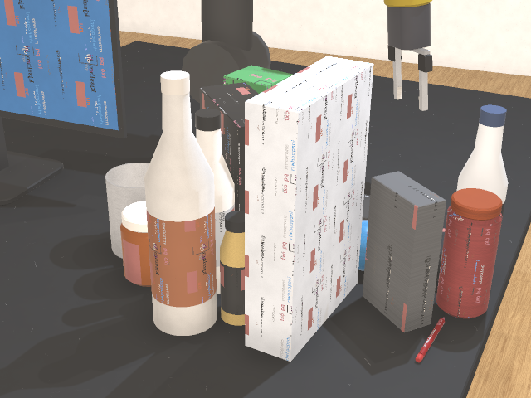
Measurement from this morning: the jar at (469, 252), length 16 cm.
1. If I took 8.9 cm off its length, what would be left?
7.1 cm
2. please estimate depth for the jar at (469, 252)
91.7 cm
